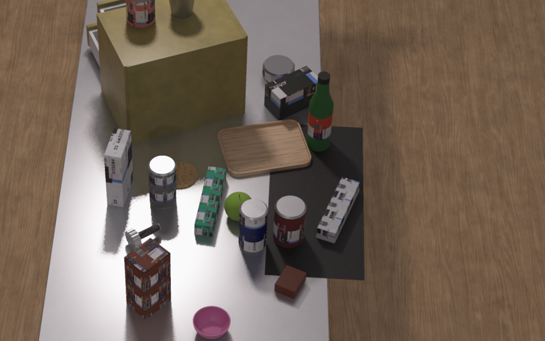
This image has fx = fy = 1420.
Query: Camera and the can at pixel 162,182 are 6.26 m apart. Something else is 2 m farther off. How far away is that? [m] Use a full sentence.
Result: It works out to 8.26 m.
